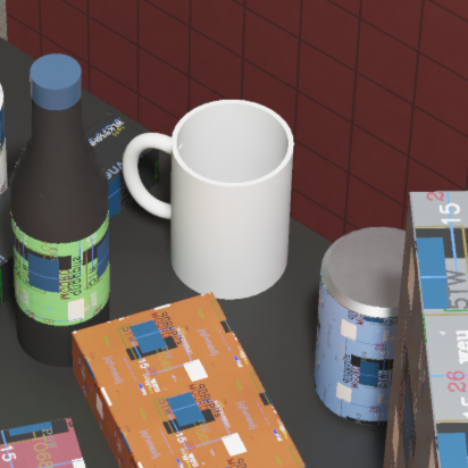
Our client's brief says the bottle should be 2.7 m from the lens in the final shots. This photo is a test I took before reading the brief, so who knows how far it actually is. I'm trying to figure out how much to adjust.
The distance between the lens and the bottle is 1.9 m.
